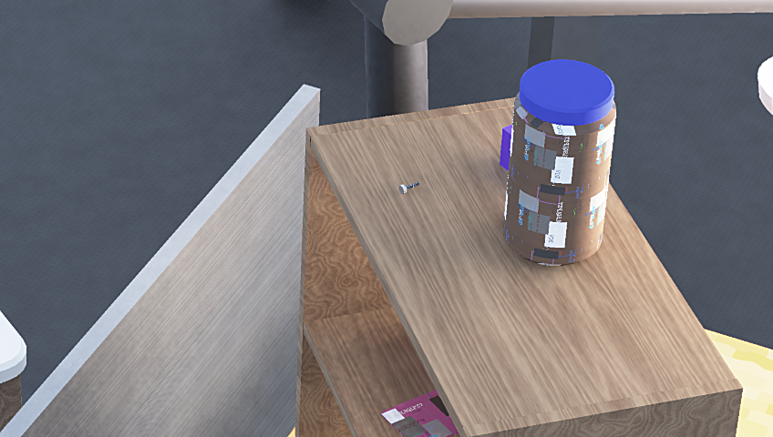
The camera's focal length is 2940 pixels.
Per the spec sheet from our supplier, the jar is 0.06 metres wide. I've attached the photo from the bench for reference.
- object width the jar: 0.06 metres.
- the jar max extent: 0.13 metres.
